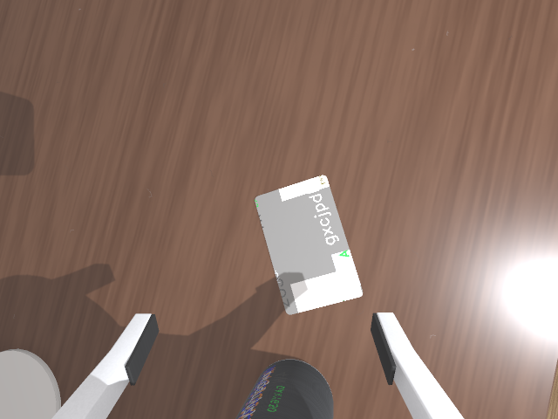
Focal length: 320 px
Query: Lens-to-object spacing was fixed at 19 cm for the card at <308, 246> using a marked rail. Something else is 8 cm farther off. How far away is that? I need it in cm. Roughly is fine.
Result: 27 cm
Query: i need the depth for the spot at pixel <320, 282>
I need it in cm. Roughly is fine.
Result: 19 cm
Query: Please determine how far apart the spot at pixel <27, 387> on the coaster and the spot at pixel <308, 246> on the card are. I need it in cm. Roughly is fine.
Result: 21 cm
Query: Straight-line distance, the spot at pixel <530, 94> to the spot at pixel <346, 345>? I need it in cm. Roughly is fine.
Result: 17 cm
